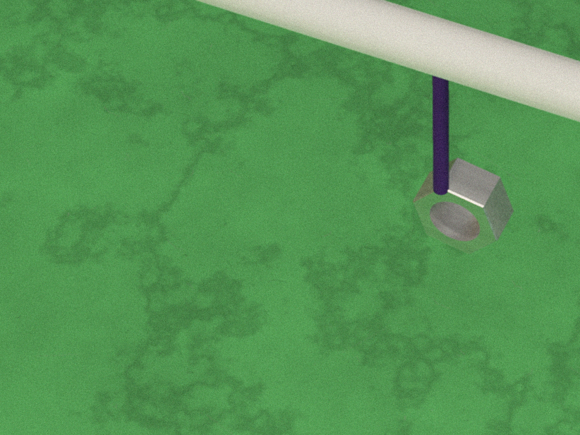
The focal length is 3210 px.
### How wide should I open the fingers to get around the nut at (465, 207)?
about 2.2 centimetres

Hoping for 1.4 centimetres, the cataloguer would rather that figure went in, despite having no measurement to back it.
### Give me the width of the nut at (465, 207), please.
about 2.2 centimetres

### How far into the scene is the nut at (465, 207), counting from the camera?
about 75.1 centimetres

